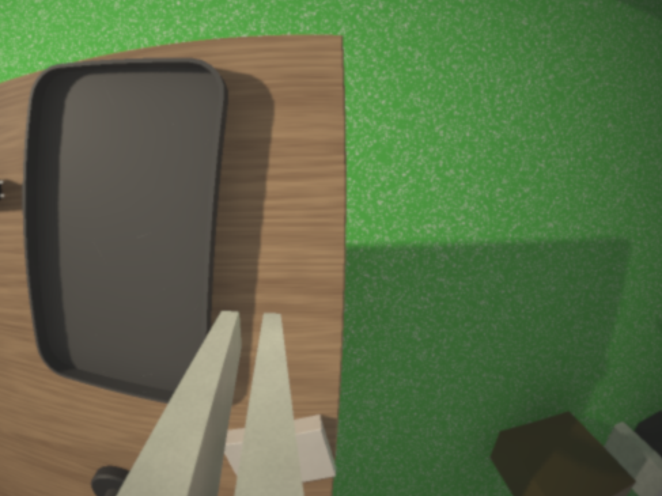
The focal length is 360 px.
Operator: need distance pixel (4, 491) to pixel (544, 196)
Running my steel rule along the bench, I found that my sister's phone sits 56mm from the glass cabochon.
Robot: It comes to 1739mm.
